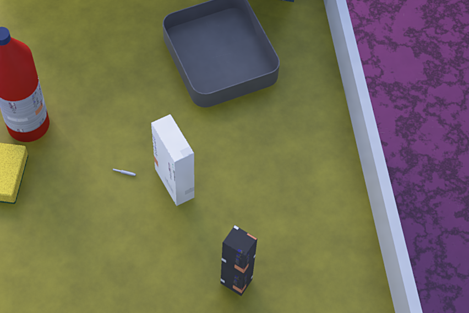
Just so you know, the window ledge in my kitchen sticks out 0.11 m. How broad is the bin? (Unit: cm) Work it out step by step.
Distance ≈ 197.1 cm
Opposite edges: (175, 64), (265, 34)
Apparent span = √((265 − 175)² + (64 − 34)²) = 95 px
Focal length ≈ 930 px
True span = distance × apparent span / focal length = 197.1 × 95 / 930 = 20.1 cm
